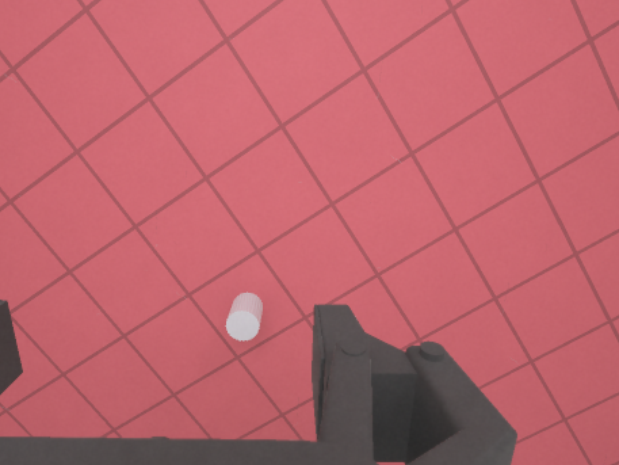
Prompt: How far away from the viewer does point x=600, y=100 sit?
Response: 24.1cm

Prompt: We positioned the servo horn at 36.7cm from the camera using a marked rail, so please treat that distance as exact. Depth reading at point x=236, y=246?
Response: 25.7cm

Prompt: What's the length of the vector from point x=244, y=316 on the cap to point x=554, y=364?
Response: 22.1cm

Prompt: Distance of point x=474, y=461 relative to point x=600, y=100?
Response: 26.2cm

